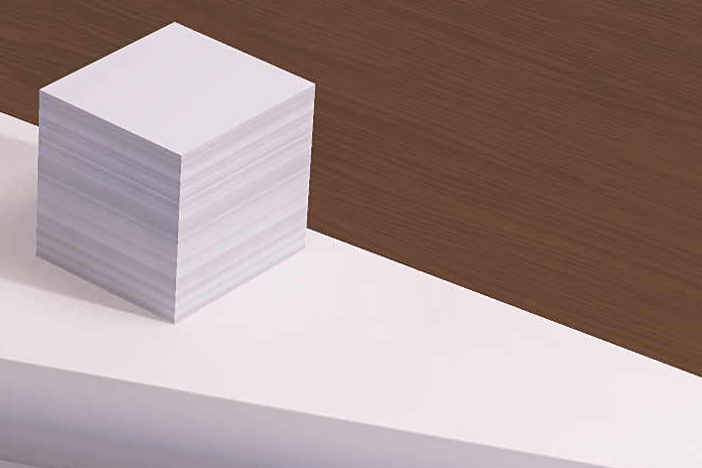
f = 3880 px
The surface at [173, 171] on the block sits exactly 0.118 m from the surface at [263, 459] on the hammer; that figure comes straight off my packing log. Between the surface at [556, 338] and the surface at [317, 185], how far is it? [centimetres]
About 177.1 cm.
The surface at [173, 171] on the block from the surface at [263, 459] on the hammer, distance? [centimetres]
11.8 cm.
